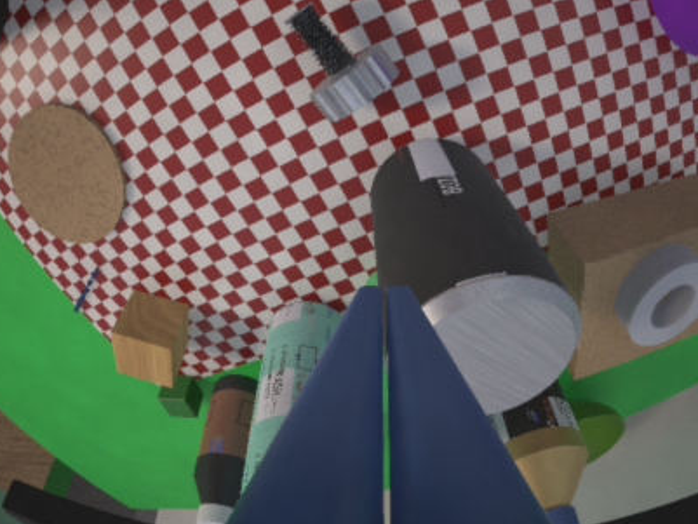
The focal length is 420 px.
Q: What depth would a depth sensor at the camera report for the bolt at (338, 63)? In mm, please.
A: 161 mm
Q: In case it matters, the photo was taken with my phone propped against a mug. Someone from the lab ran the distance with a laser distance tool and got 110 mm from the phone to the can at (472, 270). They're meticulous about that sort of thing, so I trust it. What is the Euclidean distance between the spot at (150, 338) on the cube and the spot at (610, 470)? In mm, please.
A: 497 mm
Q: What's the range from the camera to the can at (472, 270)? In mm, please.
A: 110 mm
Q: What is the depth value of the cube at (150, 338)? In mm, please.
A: 232 mm
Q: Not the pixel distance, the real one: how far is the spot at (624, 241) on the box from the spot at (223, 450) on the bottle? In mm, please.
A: 270 mm
